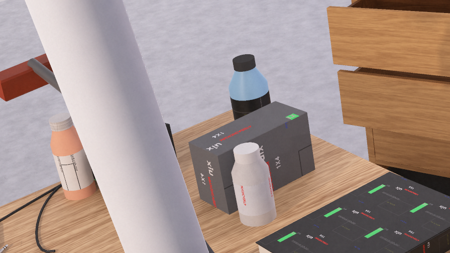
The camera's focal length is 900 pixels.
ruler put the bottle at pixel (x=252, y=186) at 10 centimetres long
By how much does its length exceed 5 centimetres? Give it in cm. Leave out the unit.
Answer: 5
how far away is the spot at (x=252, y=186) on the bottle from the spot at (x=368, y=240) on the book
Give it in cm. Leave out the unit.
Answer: 15.7
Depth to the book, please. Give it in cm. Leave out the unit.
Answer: 93.5
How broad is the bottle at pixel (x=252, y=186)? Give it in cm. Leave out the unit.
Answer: 4.3
